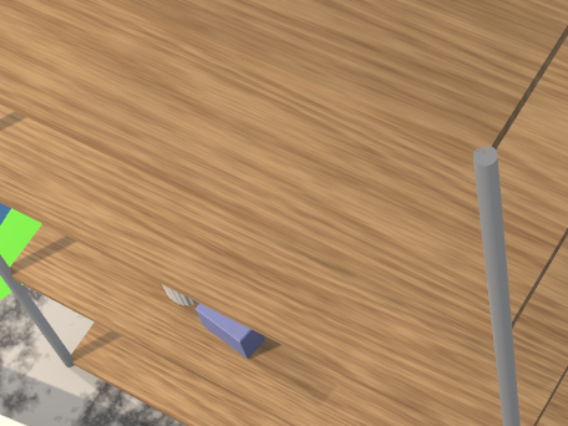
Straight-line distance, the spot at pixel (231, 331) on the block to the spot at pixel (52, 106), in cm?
approximately 26 centimetres
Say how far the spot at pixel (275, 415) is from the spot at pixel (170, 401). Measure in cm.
approximately 19 centimetres
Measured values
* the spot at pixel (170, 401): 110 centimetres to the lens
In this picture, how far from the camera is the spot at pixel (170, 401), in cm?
110 centimetres
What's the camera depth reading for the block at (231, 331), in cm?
approximately 93 centimetres
